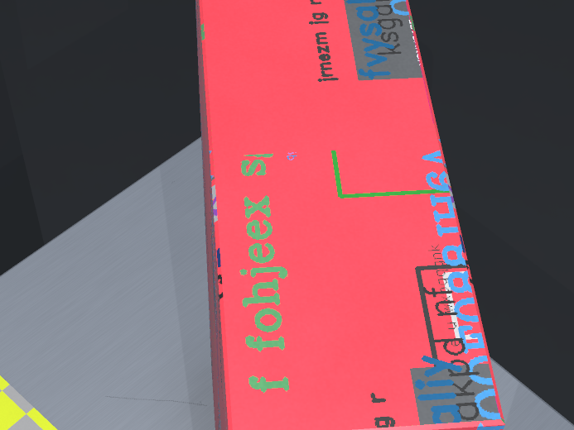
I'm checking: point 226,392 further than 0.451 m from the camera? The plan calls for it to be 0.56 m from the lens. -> no
